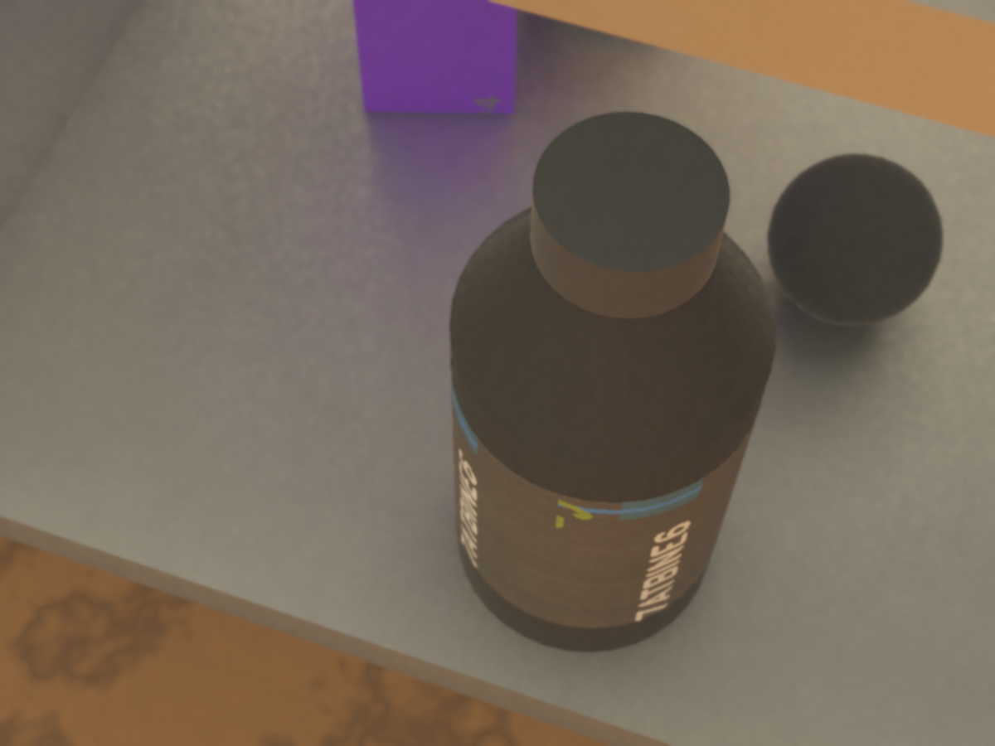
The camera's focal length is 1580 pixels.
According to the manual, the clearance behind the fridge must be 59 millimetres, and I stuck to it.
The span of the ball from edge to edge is 39 millimetres.
